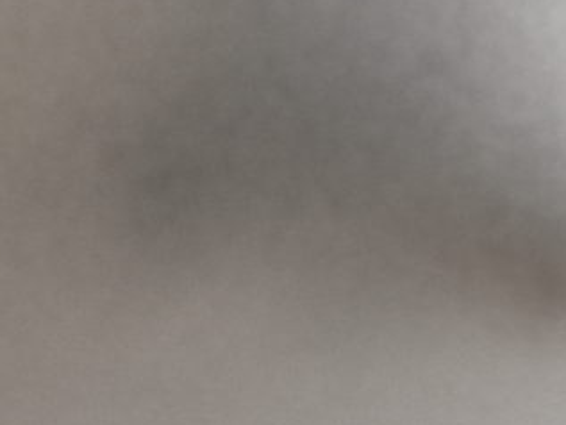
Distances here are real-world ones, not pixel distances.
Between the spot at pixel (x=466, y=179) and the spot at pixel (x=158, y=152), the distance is 3.5 centimetres.
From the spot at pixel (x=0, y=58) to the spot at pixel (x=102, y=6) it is 1.3 centimetres.
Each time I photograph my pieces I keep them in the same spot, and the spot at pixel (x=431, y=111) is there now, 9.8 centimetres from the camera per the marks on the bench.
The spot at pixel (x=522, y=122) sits 9.7 centimetres from the camera.
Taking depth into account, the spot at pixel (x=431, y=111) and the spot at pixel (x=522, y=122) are 1 centimetre apart.
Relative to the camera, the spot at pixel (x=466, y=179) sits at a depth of 10.1 centimetres.
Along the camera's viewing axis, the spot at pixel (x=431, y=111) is 9.8 centimetres out.
